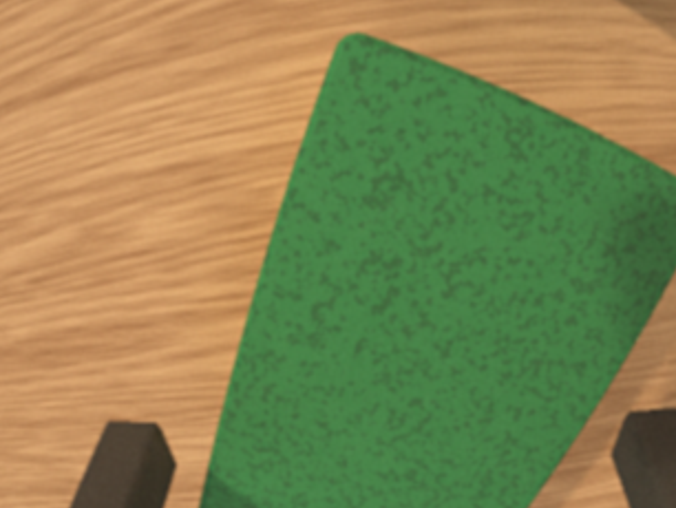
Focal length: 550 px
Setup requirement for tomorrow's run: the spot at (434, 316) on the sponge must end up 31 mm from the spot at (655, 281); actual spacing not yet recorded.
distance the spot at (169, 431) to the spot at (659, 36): 132 mm
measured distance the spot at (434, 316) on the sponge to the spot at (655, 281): 33 mm
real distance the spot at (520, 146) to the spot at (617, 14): 44 mm
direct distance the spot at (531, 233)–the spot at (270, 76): 52 mm
